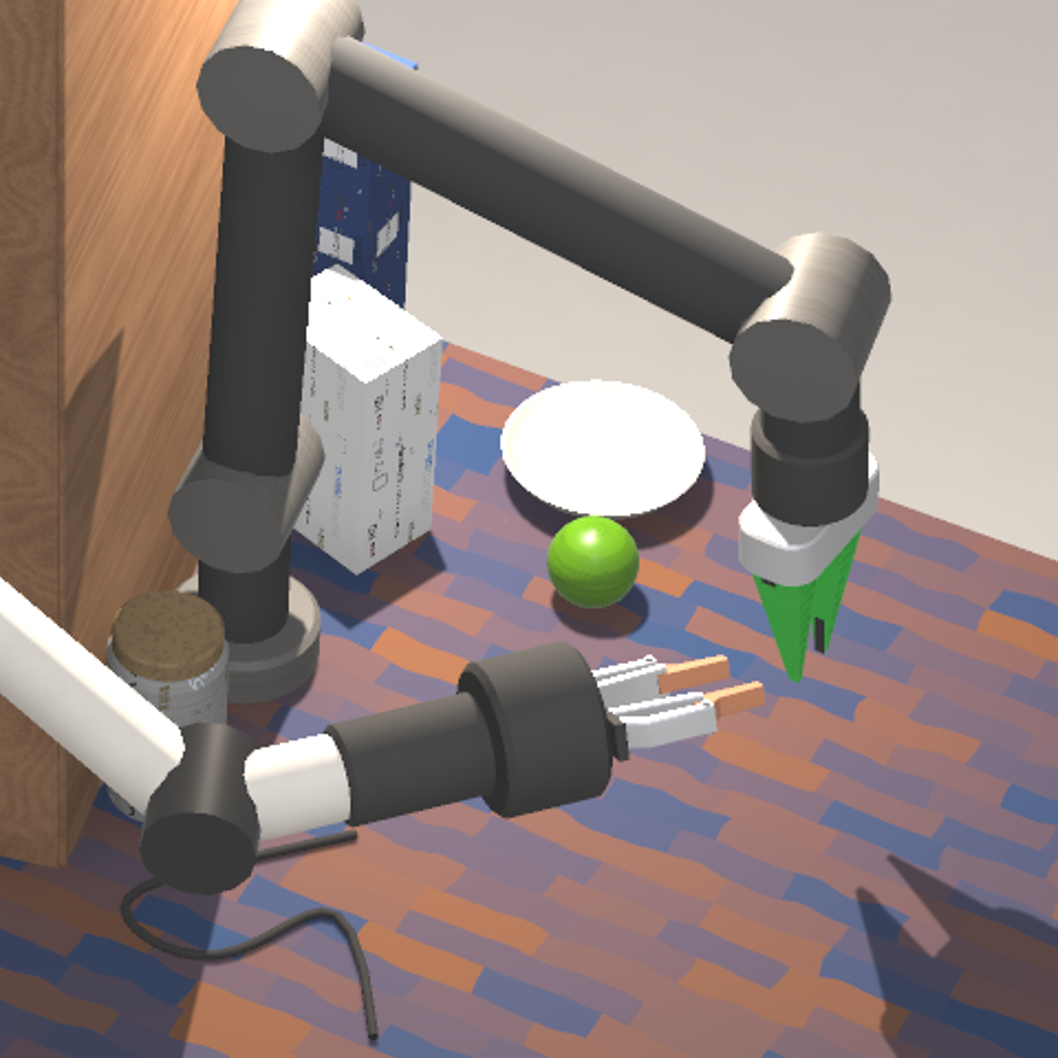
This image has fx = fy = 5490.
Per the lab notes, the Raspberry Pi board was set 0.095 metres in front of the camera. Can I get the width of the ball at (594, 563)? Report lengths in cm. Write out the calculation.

Distance from the camera ~ 335.9 cm
Edge pixels: (547, 562), (638, 562)
Size in pixels = 638 - 547 = 91 px
Physical size = distance from the camera * size in pixels / focal length = 335.9 * 91 / 5490 = 5.6 cm
